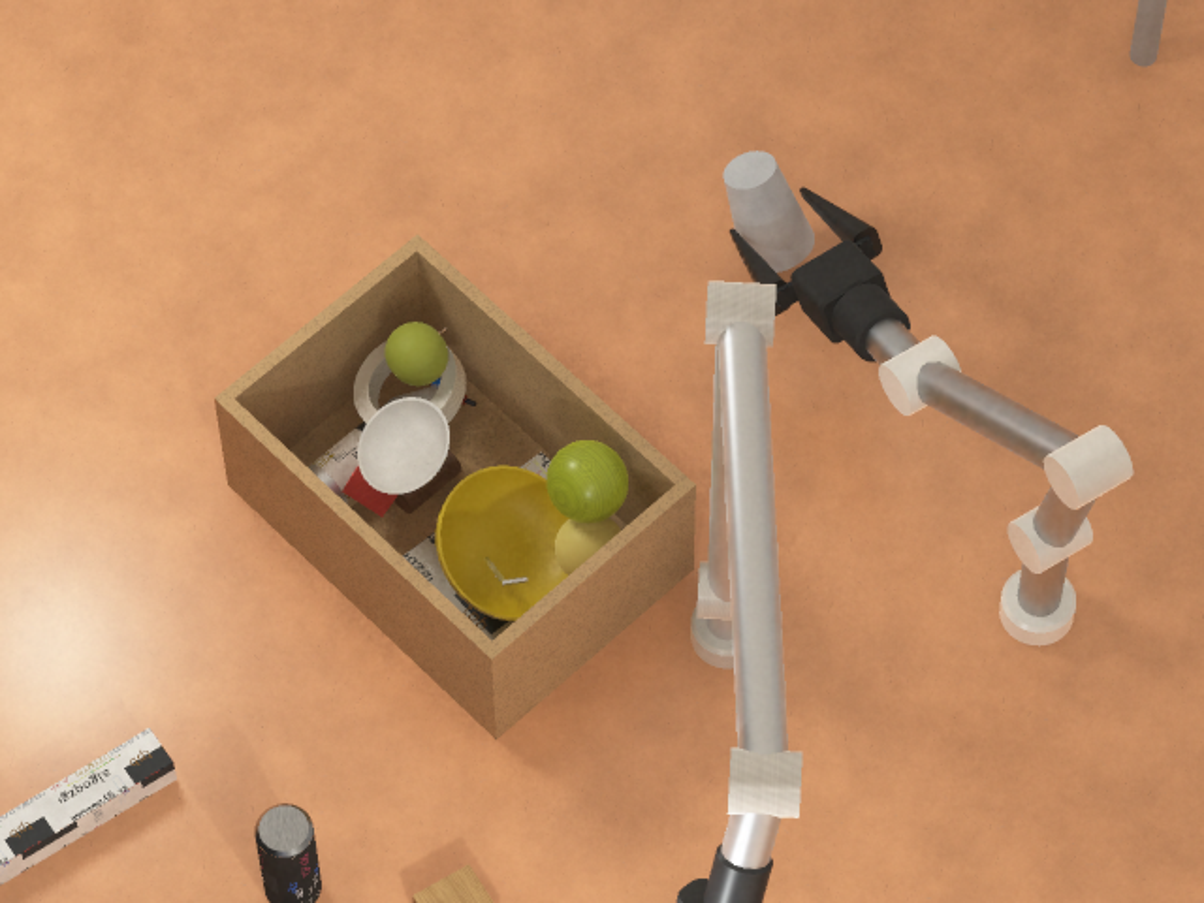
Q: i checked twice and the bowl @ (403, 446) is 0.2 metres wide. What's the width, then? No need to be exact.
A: In reality, the bowl @ (403, 446) is 0.2 metres wide.
